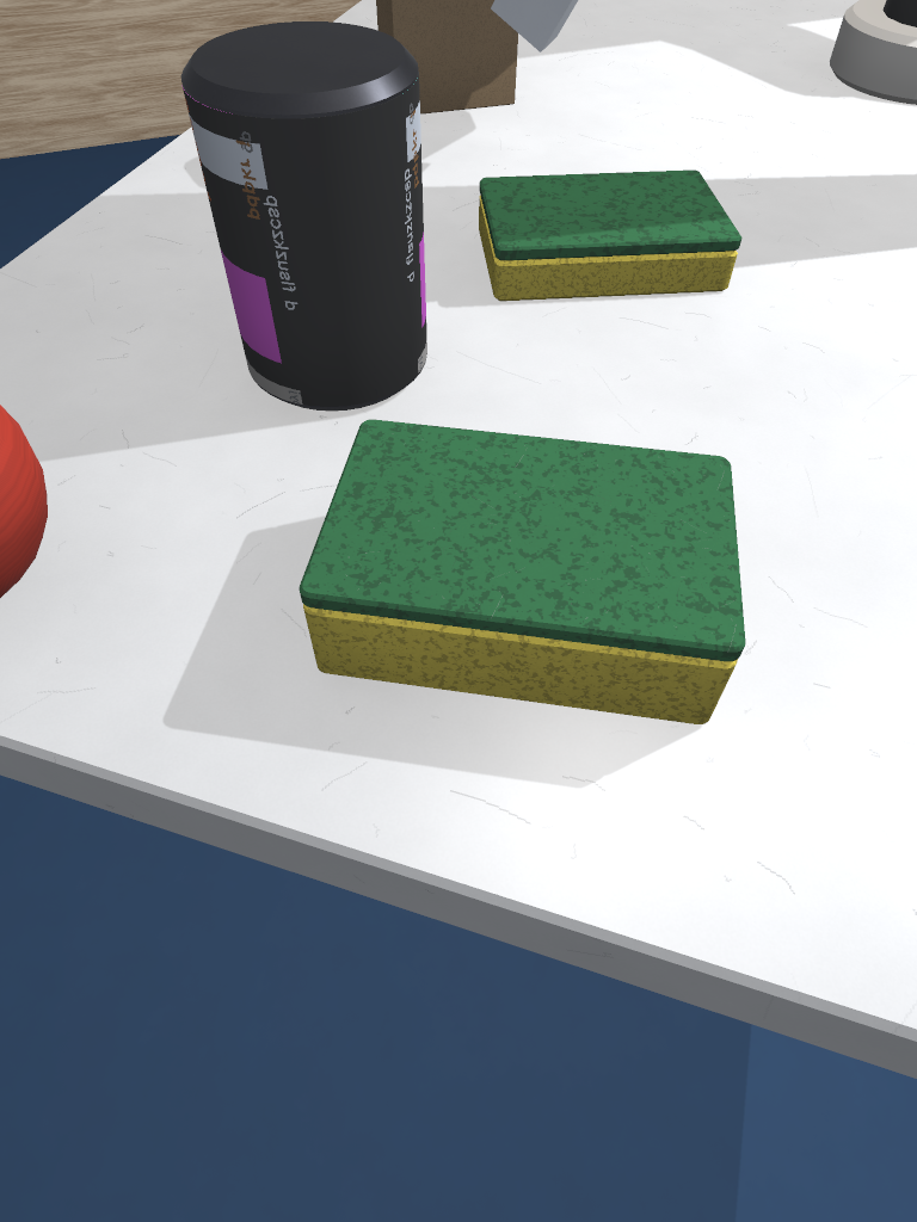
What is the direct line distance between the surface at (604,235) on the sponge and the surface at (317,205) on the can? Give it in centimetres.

A string stretched from the surface at (604,235) on the sponge to the surface at (317,205) on the can would measure 15.4 centimetres.

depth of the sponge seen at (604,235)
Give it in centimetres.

The sponge seen at (604,235) sits 35 centimetres from the camera.

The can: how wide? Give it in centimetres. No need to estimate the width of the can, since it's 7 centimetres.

Measured across, the can comes to 7 centimetres.

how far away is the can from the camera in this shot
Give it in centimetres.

The range from the camera to the can is 24.8 centimetres.

